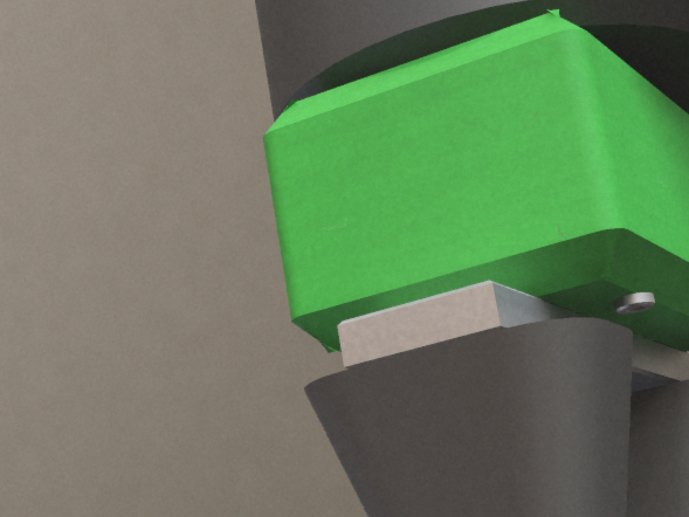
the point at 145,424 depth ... 444.7 centimeters
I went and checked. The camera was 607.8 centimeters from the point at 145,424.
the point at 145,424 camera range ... 607.8 centimeters
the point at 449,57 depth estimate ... 27.4 centimeters
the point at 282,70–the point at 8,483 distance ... 544.3 centimeters
